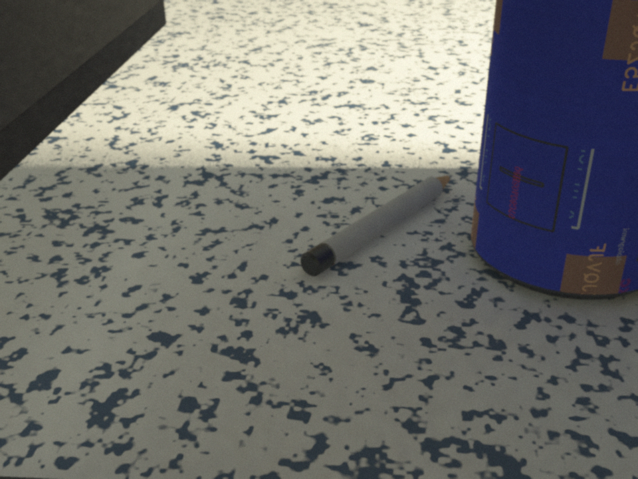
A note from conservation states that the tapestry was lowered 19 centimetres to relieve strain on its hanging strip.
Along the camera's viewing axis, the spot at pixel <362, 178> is 35.6 centimetres out.
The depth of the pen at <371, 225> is 29.5 centimetres.
